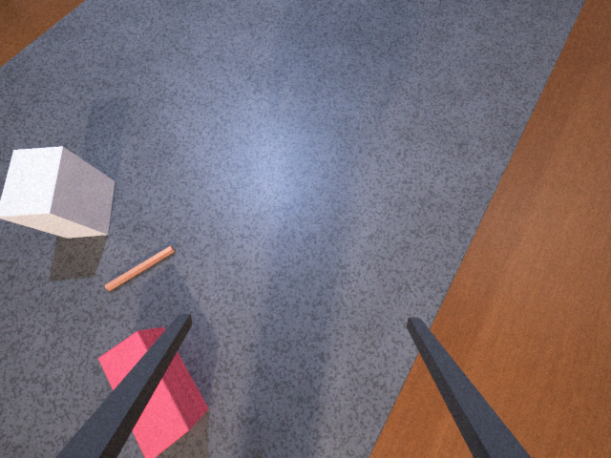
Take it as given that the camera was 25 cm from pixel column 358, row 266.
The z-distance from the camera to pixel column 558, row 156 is 118.4 cm.
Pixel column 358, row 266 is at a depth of 25 cm.
